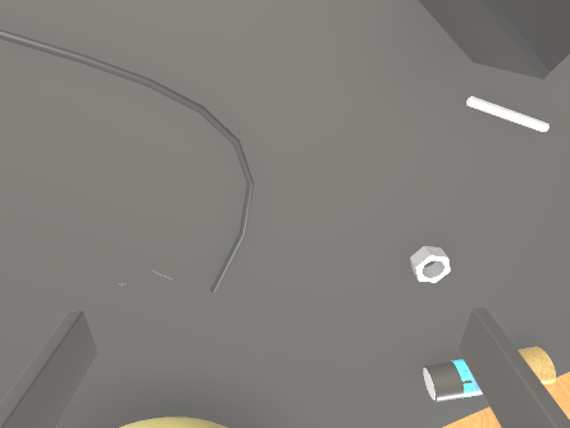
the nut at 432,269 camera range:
180 mm
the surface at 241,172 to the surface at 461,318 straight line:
154 mm
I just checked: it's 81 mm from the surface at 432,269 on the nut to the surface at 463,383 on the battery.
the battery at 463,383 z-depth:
204 mm
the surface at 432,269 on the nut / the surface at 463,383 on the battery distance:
81 mm
